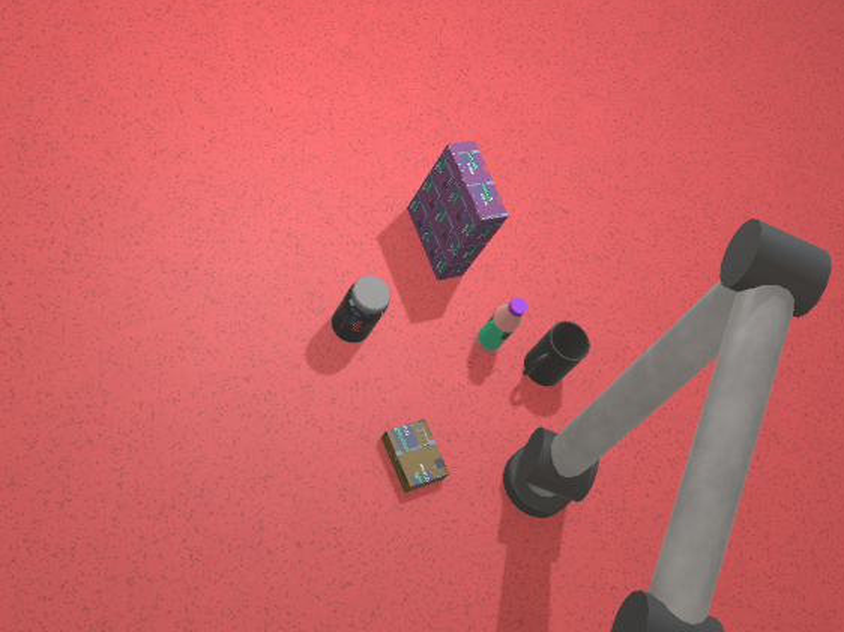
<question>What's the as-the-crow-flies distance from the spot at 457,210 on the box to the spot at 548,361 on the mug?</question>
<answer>0.3 m</answer>
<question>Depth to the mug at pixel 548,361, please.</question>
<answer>2.04 m</answer>
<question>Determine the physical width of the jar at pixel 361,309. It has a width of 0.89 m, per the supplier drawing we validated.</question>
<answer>About 0.06 m, going by the photo. Is 0.89 m a typo?</answer>
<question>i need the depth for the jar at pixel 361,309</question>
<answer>1.9 m</answer>
